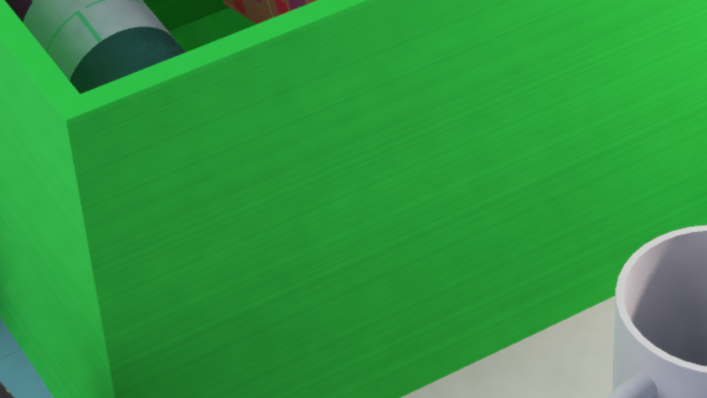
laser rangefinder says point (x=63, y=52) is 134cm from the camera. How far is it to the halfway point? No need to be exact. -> 67cm
